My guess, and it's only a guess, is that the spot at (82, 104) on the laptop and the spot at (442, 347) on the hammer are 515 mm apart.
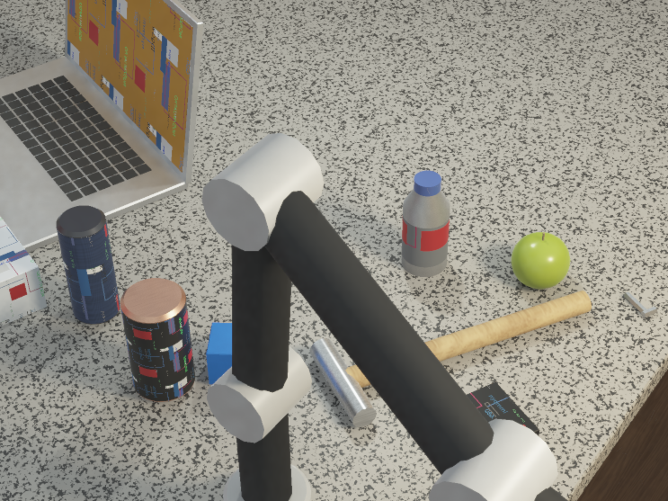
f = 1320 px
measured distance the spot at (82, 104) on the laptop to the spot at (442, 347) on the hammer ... 657 mm
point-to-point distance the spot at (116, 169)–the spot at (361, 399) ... 510 mm
